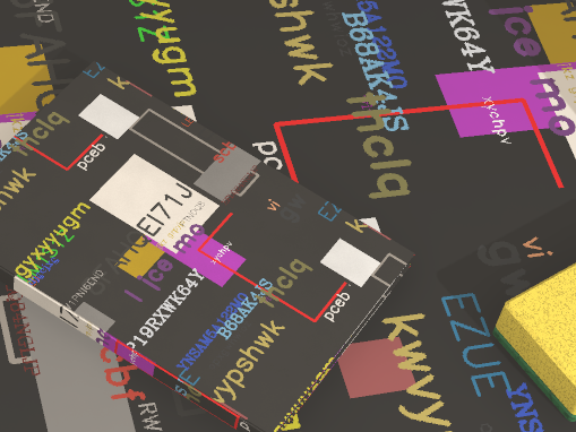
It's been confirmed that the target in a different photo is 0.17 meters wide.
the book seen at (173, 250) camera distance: 1.036 meters
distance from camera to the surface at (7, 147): 1.061 meters
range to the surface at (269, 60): 1.152 meters
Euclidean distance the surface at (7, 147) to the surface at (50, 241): 0.069 meters
